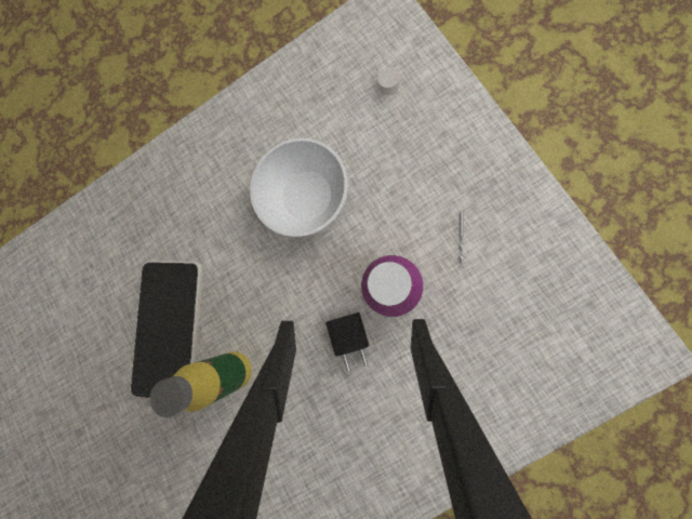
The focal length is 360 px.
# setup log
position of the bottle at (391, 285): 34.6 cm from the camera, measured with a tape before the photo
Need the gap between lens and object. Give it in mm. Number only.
346
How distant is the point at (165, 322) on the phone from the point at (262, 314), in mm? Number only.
159
